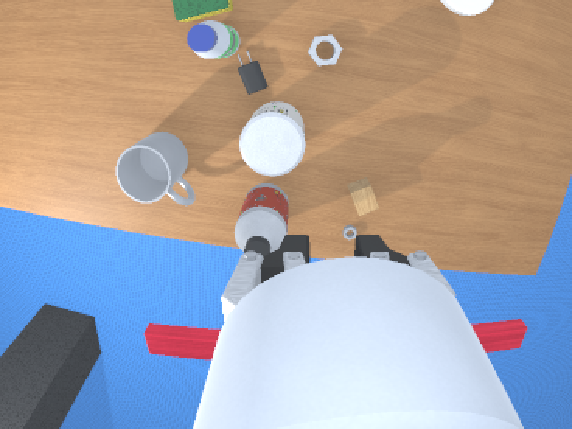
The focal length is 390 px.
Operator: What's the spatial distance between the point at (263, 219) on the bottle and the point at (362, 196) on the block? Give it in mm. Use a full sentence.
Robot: As the crow flies, the point at (263, 219) on the bottle to the point at (362, 196) on the block is 150 millimetres.
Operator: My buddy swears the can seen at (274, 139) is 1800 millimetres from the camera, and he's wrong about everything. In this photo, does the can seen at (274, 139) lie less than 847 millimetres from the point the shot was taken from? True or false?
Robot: True
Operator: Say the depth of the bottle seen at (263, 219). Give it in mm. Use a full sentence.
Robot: The distance from the camera to the bottle seen at (263, 219) is 461 millimetres.
